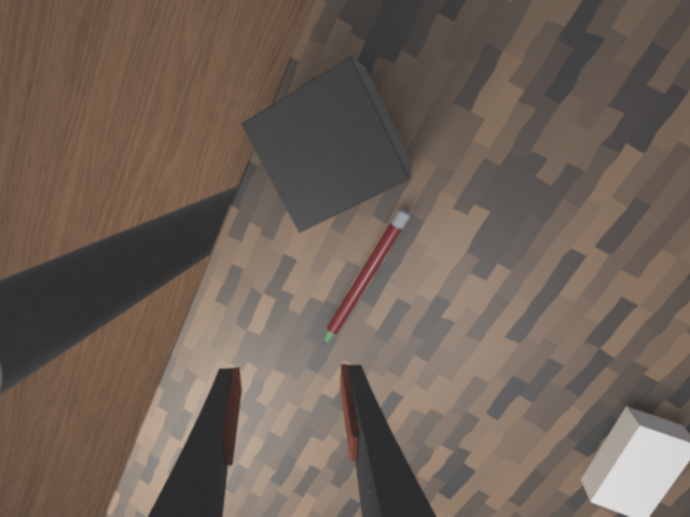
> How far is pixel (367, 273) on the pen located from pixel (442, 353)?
Roughly 72mm.
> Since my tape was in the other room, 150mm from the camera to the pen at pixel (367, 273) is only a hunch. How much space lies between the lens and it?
Roughly 274mm.
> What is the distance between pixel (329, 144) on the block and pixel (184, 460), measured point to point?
Roughly 142mm.
